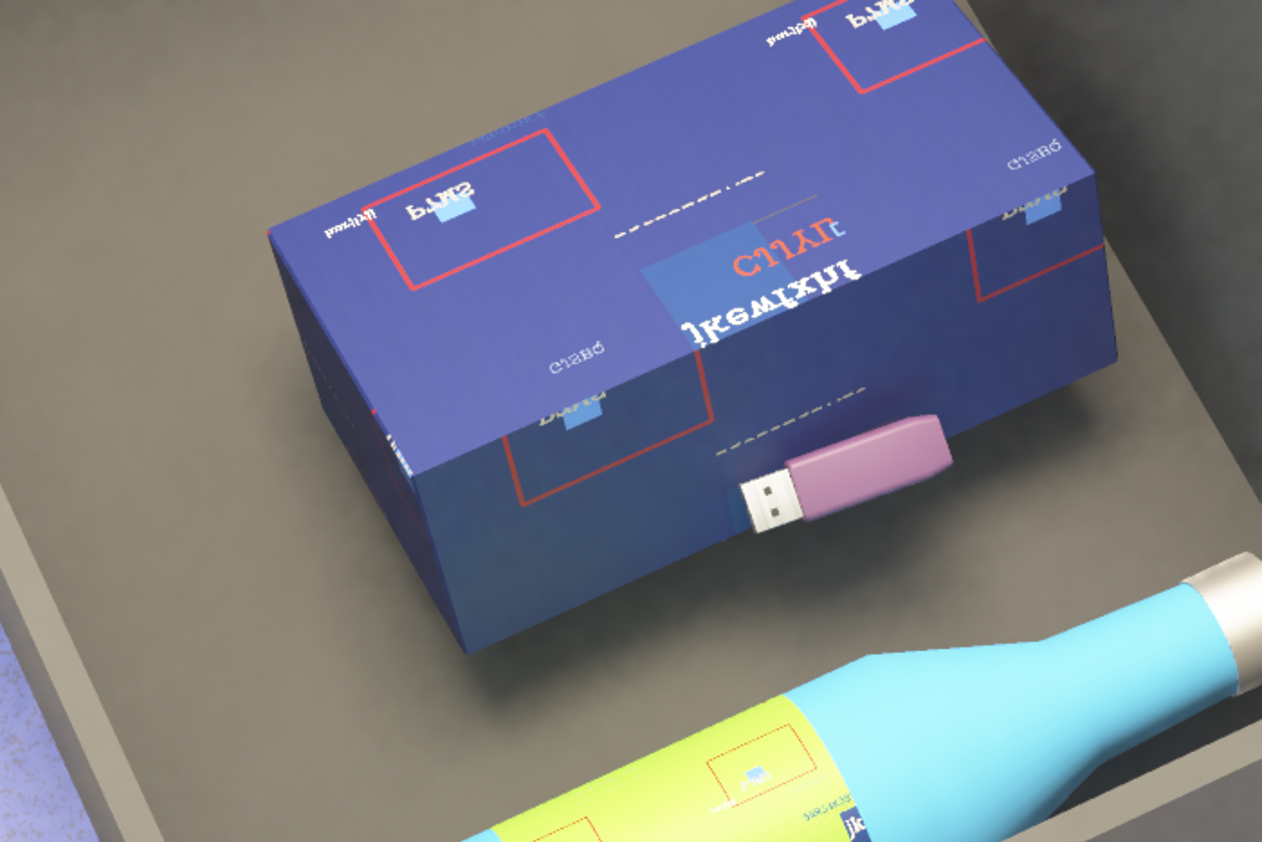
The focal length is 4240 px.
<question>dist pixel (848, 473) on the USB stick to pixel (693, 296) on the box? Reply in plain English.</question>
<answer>Going straight from pixel (848, 473) on the USB stick to pixel (693, 296) on the box covers 5.8cm.</answer>
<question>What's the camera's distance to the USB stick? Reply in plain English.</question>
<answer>The distance from the camera to the USB stick is 99.4cm.</answer>
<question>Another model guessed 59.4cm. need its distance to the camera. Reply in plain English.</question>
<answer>The distance between the lens and the USB stick is 99.4cm.</answer>
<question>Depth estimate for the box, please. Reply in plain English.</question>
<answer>The box is at a depth of 97.5cm.</answer>
